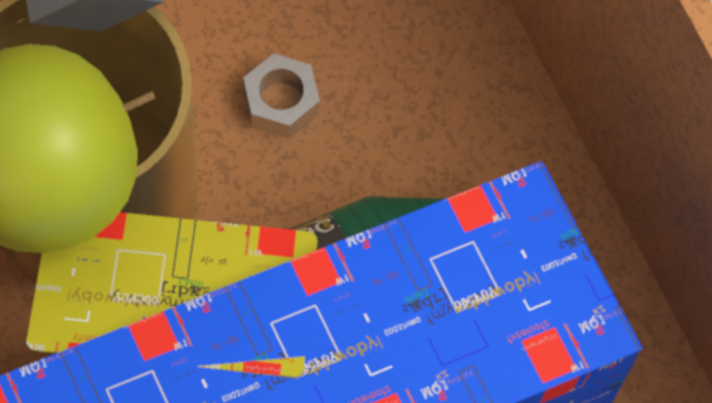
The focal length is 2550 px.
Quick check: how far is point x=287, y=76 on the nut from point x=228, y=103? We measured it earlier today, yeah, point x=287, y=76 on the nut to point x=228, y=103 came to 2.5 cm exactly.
It comes to 2.5 cm.

